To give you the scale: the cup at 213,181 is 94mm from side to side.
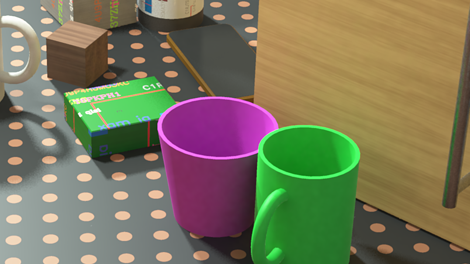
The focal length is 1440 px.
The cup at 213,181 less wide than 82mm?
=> no
